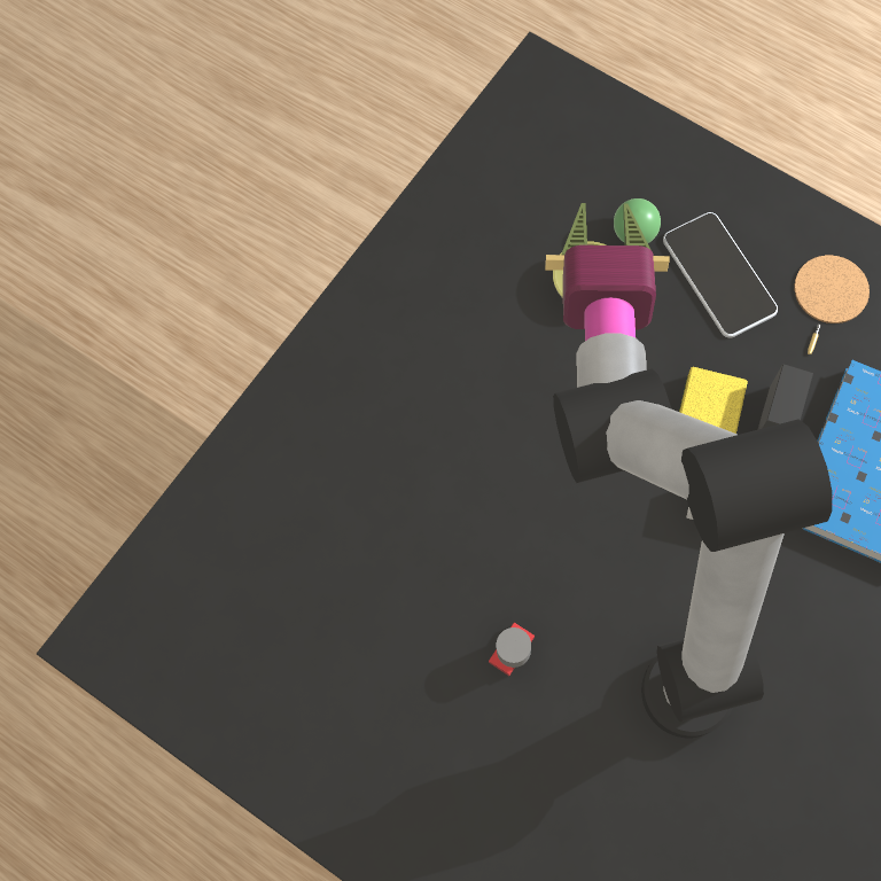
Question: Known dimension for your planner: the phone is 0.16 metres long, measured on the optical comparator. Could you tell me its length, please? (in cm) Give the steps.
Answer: Actual span = 16.0 cm (from the question)
No estimate is needed, so the answer is 16.0 cm.
